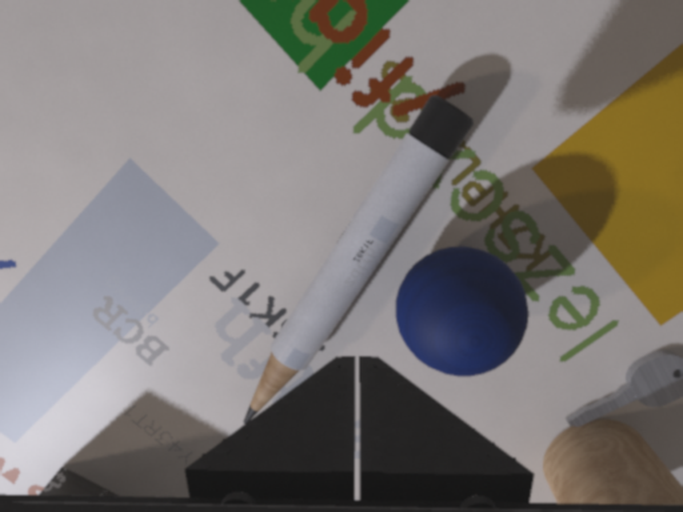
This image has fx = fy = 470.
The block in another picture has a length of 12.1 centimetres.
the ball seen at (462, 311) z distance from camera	13.7 centimetres
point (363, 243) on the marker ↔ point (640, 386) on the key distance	12.5 centimetres
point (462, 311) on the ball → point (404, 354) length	5.7 centimetres
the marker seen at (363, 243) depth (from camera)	15.8 centimetres
